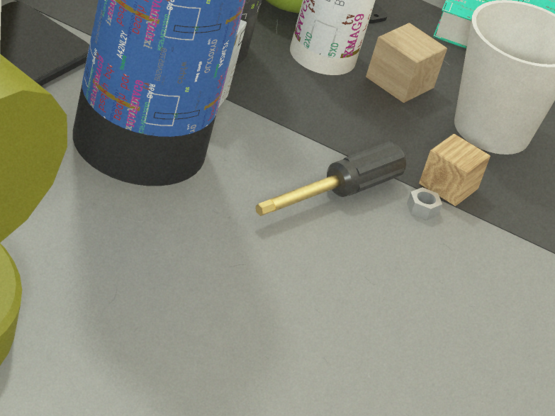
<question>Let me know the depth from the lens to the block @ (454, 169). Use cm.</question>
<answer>around 122.6 cm</answer>
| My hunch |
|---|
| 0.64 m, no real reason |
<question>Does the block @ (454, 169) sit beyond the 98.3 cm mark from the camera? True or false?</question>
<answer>true</answer>
